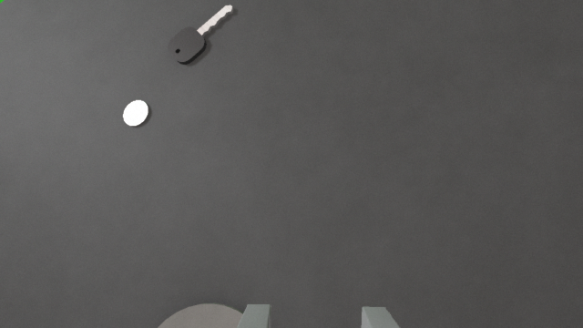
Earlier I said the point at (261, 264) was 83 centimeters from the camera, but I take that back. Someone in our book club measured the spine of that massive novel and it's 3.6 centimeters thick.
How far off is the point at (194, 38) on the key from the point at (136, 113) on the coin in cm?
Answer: 7.2 centimeters
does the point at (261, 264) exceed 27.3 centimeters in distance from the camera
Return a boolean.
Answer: false
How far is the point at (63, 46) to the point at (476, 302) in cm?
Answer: 36.3 centimeters
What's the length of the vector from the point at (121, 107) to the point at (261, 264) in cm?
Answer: 16.4 centimeters
